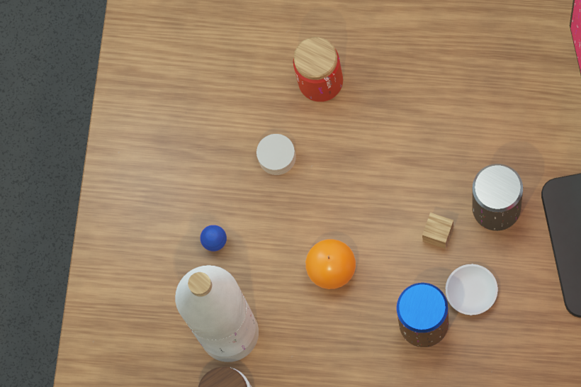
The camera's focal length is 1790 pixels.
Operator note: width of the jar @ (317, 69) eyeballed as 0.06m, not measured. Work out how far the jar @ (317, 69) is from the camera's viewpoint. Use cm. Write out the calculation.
Actual size: about 6.8 cm
Edges: (295, 74), (339, 63)
Size in the image = sqrt((339 - 295)^2 + (74 - 63)^2) = 45 px
Distance from the camera = focal length * actual size / size in the image = 1790 * 6.8 / 45 = 270.5 cm
